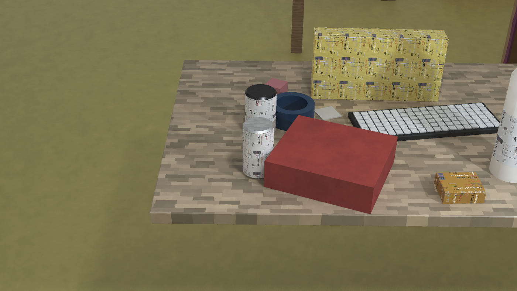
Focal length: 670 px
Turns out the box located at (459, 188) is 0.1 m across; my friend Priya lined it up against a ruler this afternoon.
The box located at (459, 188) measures 0.1 m across.
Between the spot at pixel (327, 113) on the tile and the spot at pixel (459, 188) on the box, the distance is 0.5 m.
